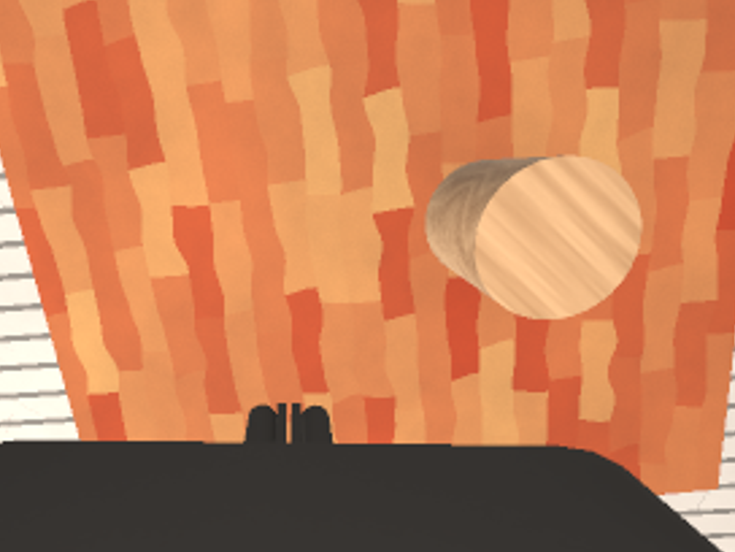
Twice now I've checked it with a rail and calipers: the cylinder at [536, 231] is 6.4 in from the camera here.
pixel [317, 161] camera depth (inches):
8.5
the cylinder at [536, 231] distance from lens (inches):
6.4
